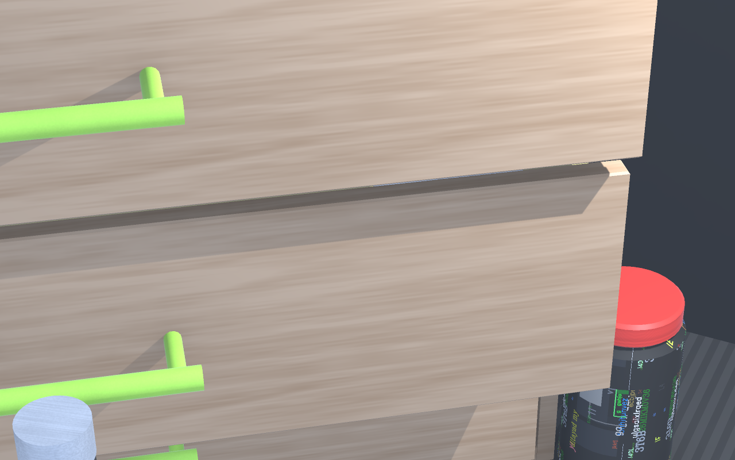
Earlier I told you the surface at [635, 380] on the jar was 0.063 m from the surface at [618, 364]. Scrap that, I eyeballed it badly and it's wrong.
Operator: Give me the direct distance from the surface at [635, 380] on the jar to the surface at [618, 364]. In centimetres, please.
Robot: 1.4
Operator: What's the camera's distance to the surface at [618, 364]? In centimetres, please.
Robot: 84.2
